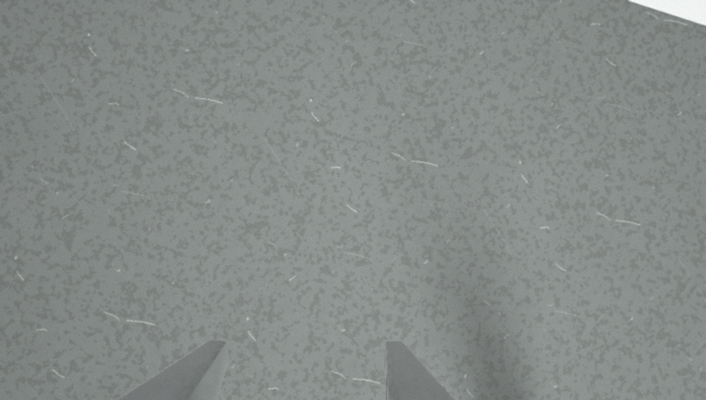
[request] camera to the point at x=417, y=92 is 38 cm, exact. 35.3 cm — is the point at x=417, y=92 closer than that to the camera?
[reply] No
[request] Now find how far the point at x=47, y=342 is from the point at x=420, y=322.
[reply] 31.5 cm
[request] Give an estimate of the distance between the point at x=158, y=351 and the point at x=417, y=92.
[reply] 31.9 cm
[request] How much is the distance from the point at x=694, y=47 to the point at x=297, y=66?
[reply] 37.9 cm
